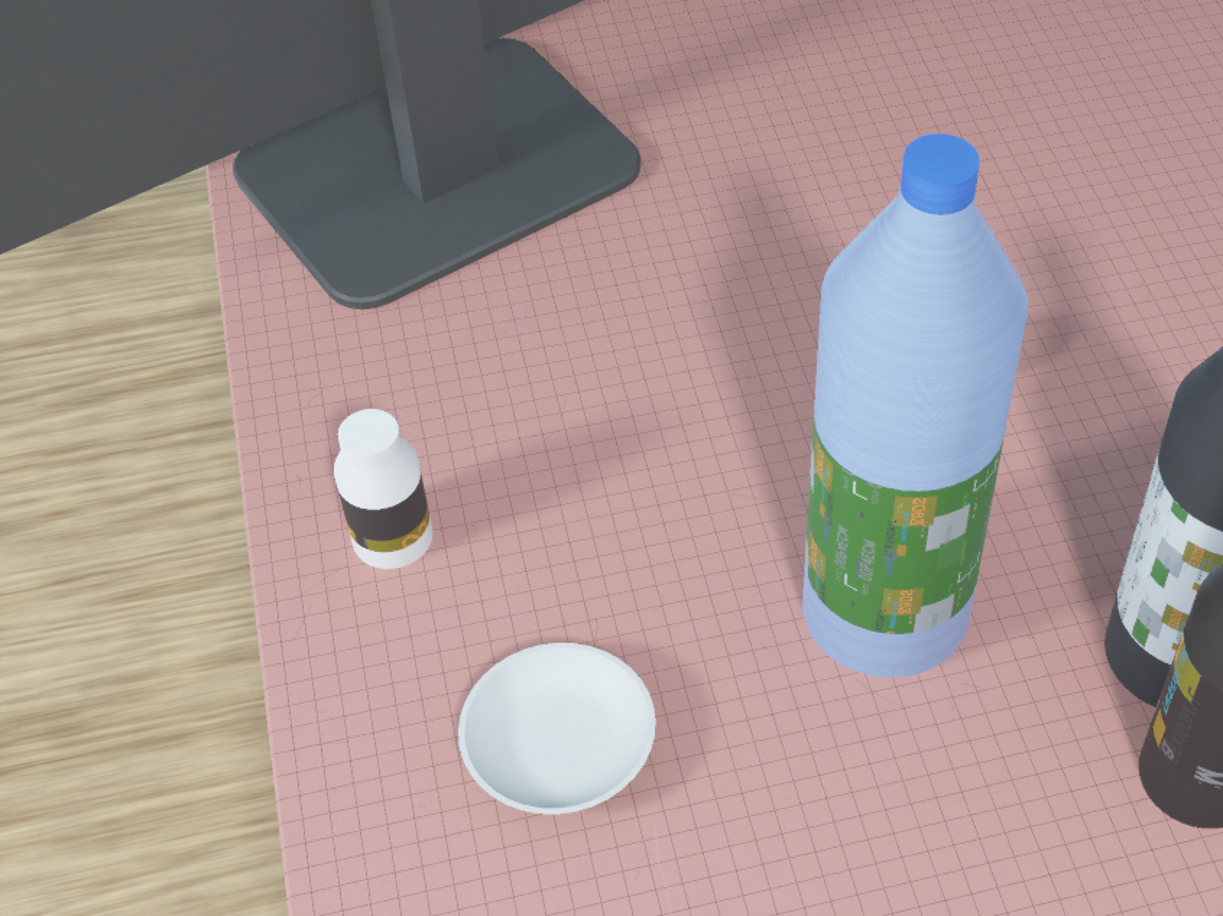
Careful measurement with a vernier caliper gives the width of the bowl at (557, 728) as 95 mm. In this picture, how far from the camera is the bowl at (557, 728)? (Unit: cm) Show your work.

Real size ≈ 9.5 cm, as given
Opposite edges: (458, 728), (654, 728)
Size in pixels = 654 - 458 = 196 px
Focal length ≈ 1830 px
Depth = focal length × real size / size in pixels = 1830 × 9.5 / 196 = 88.7 cm
